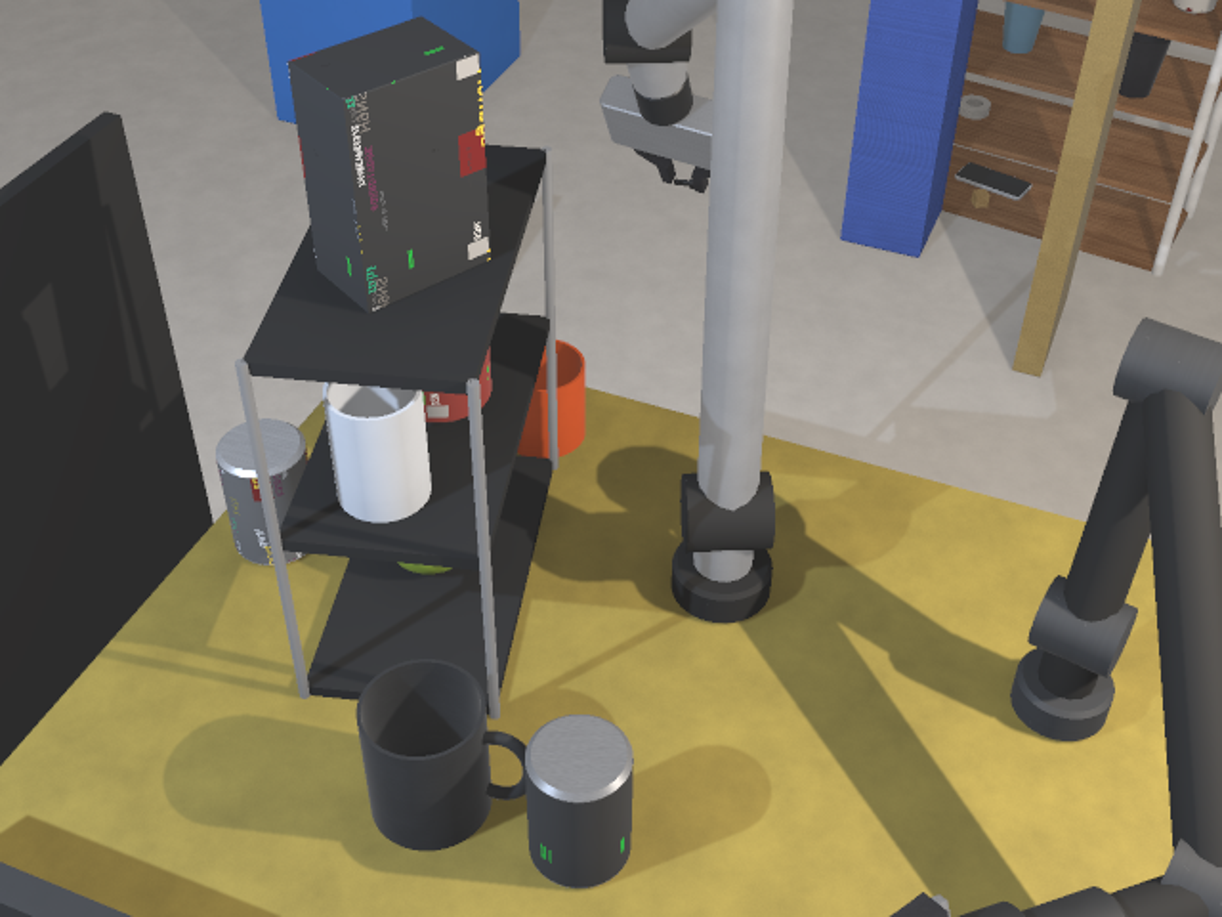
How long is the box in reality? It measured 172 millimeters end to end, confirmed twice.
It's 172 millimeters long.
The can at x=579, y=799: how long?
124 millimeters end to end.
